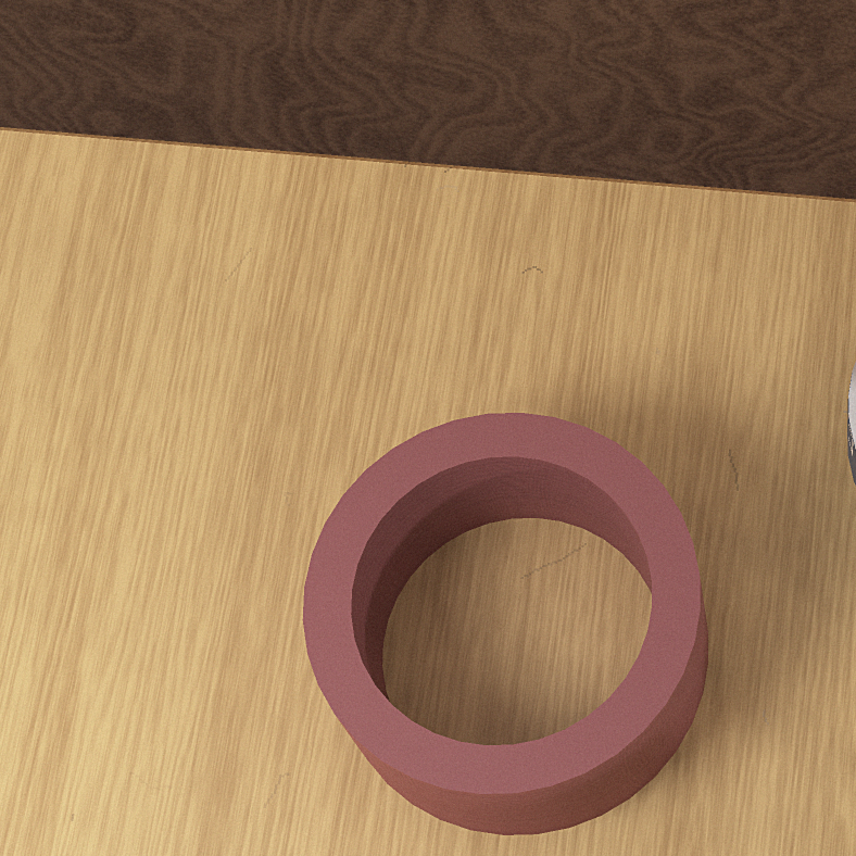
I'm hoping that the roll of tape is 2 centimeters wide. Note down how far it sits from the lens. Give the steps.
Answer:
Physical size ~ 9.9 cm
Edge pixels: (310, 664), (701, 586)
Apparent size = sqrt((701 - 310)**2 + (664 - 586)**2) = 399 px
Focal length ~ 2490 px
Distance from the camera = focal length * physical size / apparent size = 2490 * 9.9 / 399 = 61.8 cm
